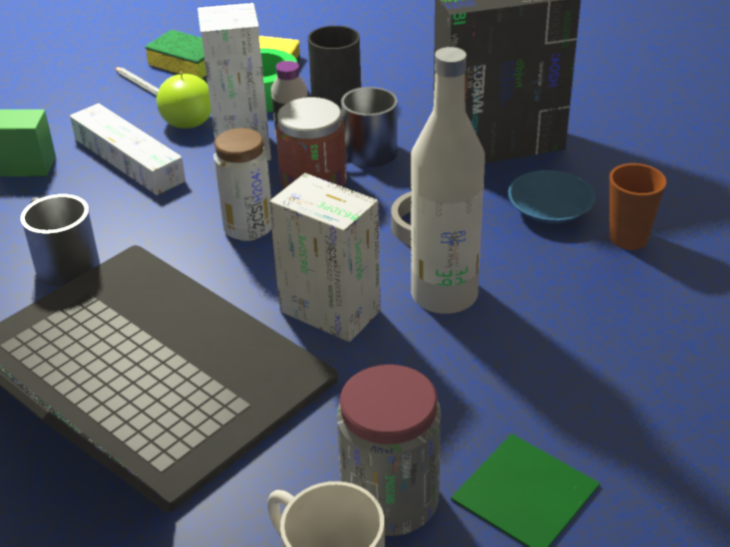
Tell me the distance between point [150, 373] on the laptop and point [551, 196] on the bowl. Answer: approx. 552 mm
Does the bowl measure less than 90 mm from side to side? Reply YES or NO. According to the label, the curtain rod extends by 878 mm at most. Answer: NO
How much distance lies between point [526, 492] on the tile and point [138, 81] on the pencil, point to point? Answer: approx. 917 mm
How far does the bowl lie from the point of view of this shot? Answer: approx. 1367 mm
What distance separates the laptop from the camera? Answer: approx. 1096 mm
